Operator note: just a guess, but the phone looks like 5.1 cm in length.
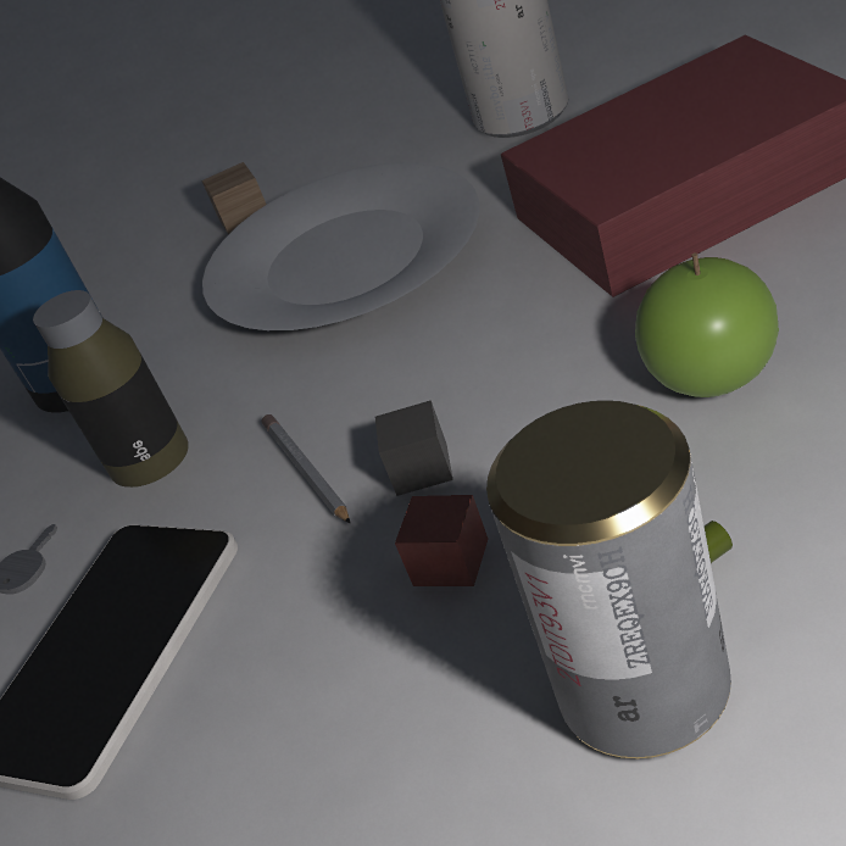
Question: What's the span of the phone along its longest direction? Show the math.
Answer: Distance: about 56.1 cm
Endpoints: (16, 789), (194, 529)
Size in pixels = sqrt((194 - 16)^2 + (789 - 529)^2) = 315 px
Focal length: about 1240 px
Real size = distance * size in pixels / focal length = 56.1 * 315 / 1240 = 14.3 cm
